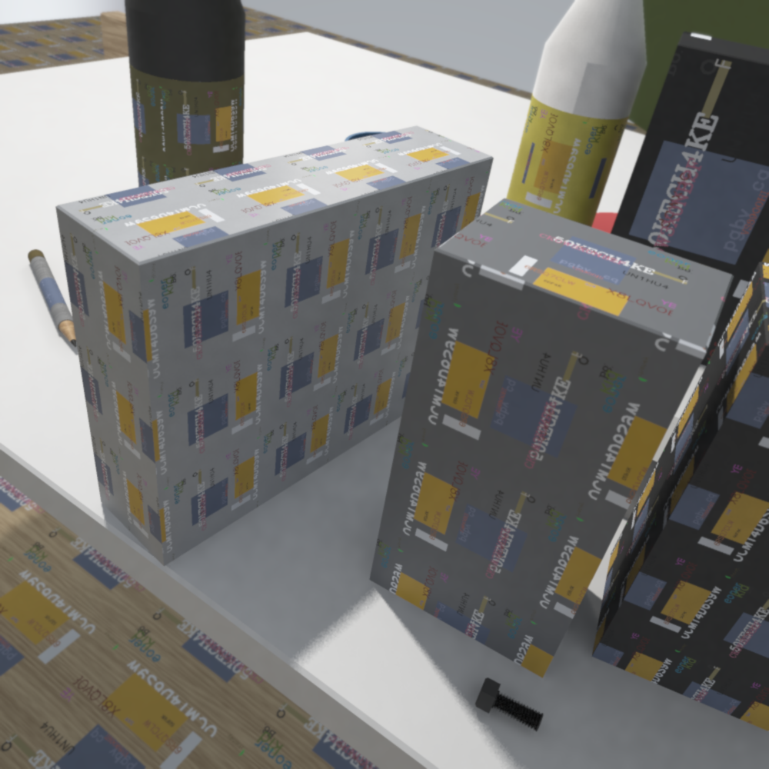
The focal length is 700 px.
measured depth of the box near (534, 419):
9.8 in
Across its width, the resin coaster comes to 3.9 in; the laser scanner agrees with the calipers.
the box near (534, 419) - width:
3.6 in
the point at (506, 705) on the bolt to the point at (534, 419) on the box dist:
5.1 in
